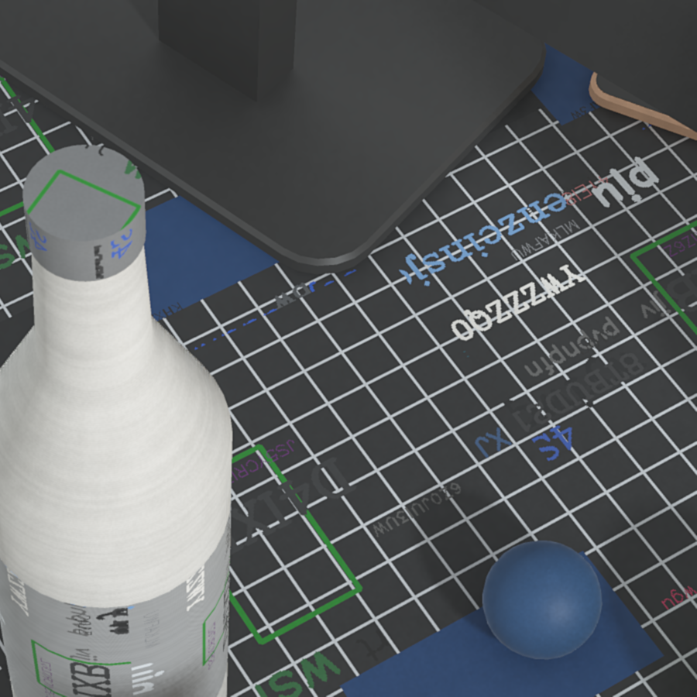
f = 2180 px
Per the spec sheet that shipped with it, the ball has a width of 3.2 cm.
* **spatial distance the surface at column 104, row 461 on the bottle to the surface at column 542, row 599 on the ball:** 17.7 cm
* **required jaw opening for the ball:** 3.2 cm
